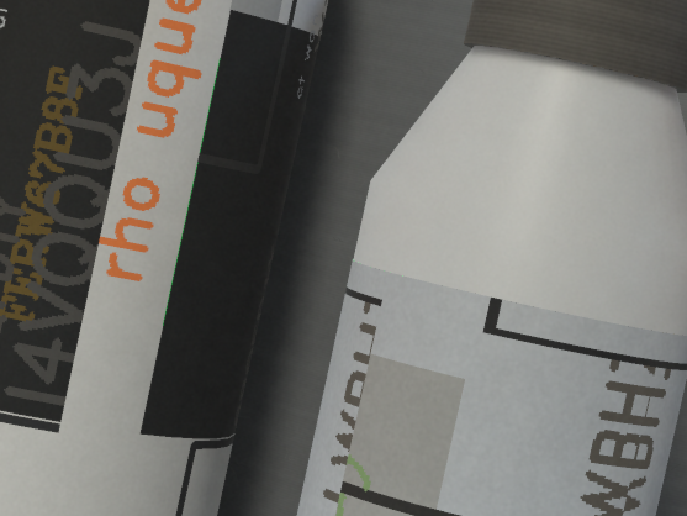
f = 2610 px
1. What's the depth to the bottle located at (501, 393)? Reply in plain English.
Close to 323 mm.
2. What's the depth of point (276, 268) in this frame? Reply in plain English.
About 422 mm.
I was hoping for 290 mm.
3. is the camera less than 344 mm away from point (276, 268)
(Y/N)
N
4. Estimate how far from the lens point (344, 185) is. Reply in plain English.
414 mm, roughly.
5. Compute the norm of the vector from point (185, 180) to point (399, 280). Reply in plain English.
roughly 55 mm
